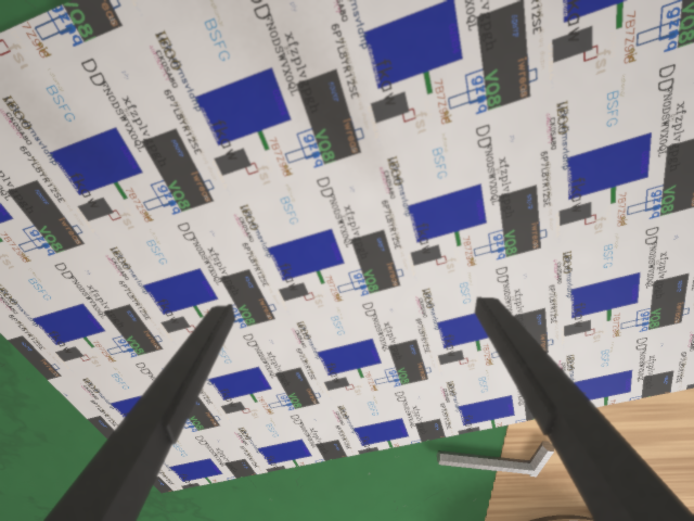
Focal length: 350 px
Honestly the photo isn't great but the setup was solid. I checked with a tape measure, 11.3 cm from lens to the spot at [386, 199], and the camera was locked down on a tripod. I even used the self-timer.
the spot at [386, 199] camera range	11.3 cm
